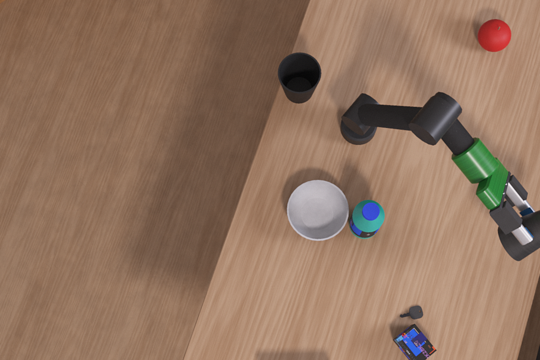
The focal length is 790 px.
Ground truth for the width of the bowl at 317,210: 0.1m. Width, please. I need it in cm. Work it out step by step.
Actual span: about 10.0 cm, as given
There's nothing to calculate: the width is 10.0 cm.
